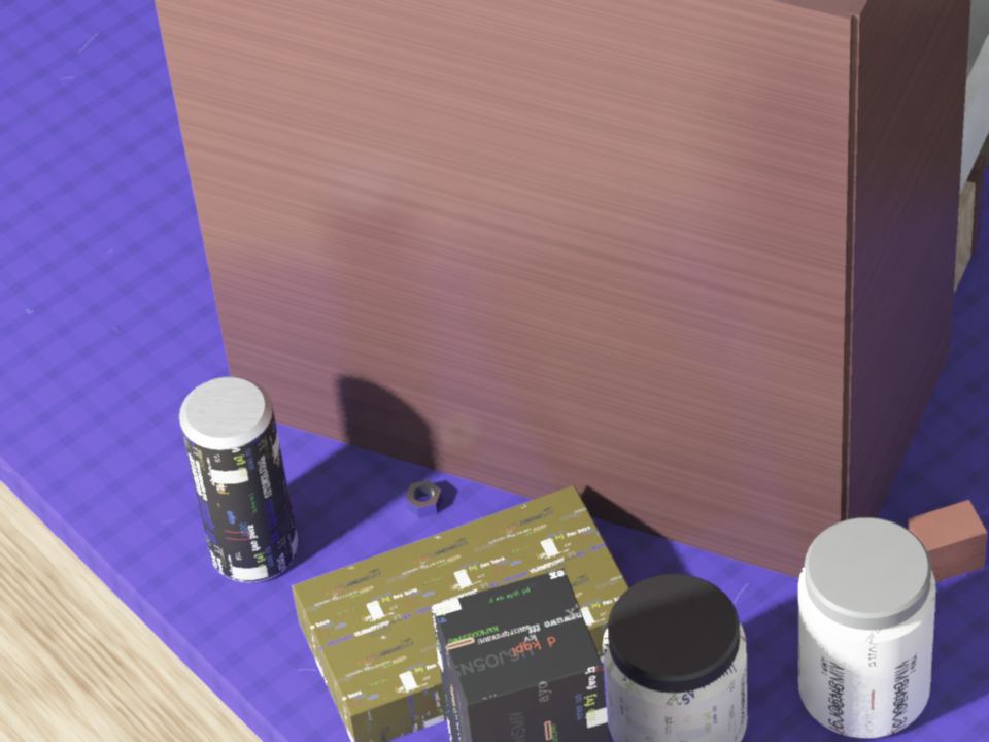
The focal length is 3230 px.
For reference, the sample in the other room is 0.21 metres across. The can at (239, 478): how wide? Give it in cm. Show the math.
Depth: about 185.9 cm
Endpoints: (194, 488), (284, 471)
Span in pixels = sqrt((284 - 194)^2 + (488 - 471)^2) = 92 px
Real span = depth * span in pixels / focal length = 185.9 * 92 / 3230 = 5.3 cm
